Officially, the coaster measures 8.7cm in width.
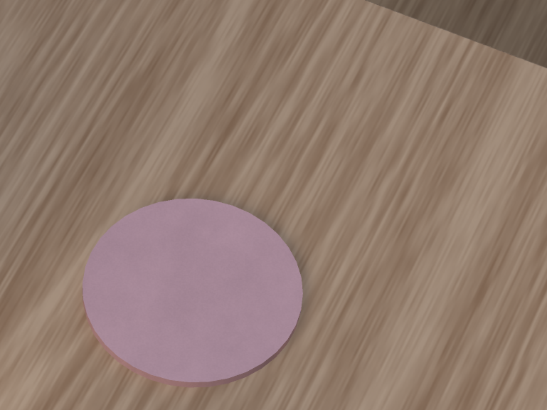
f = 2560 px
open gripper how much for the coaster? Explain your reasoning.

Physical size = 8.7 cm (given)
No estimate is needed, so the answer is 8.7 cm.
